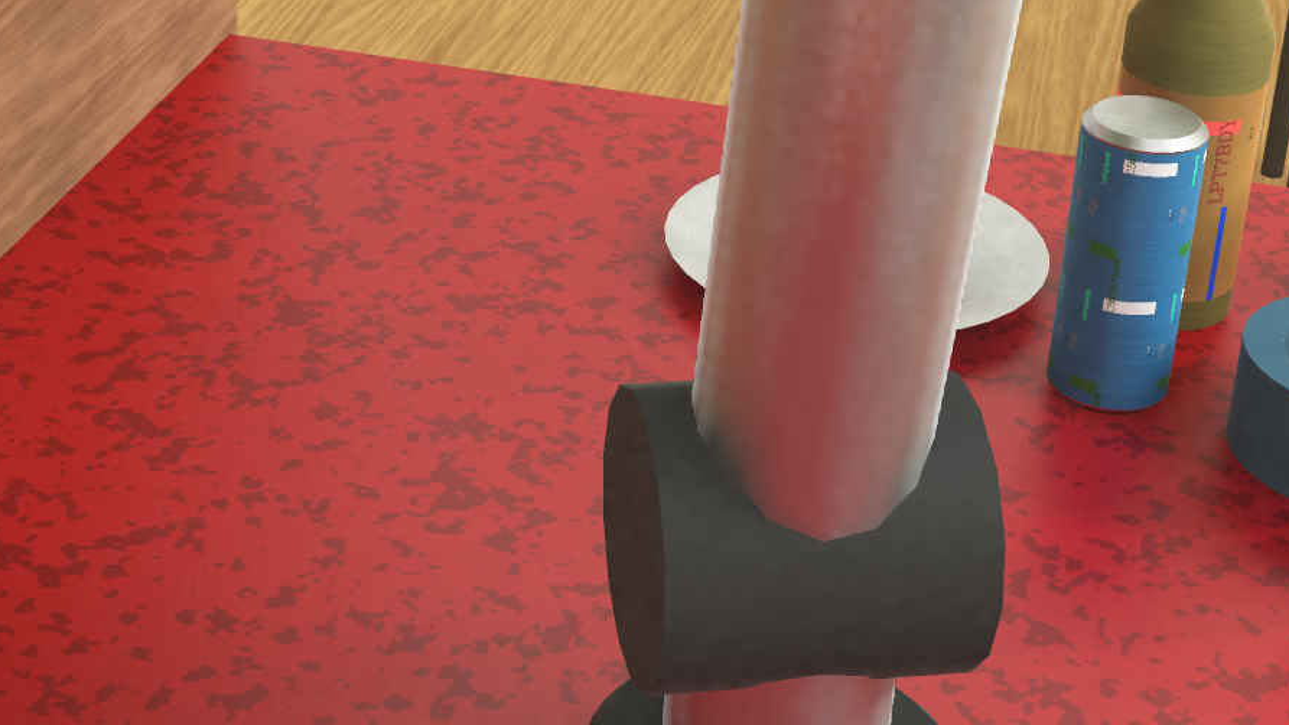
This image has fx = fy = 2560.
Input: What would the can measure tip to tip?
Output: 0.14 metres.
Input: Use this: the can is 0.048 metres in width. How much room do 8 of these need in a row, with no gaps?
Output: It works out to 0.384 metres.
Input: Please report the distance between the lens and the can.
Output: 1.008 metres from the camera.
